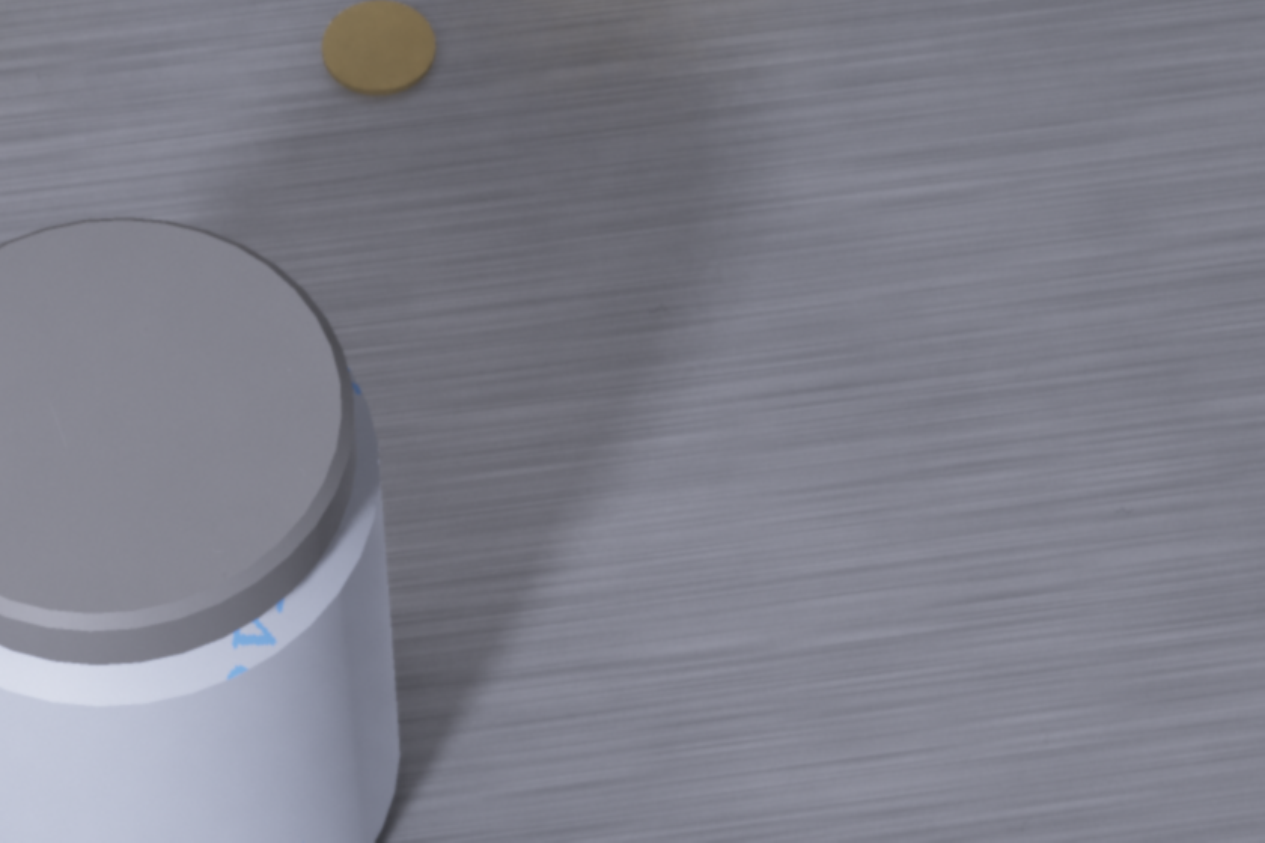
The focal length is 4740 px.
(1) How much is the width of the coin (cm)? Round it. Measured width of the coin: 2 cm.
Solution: 2 cm
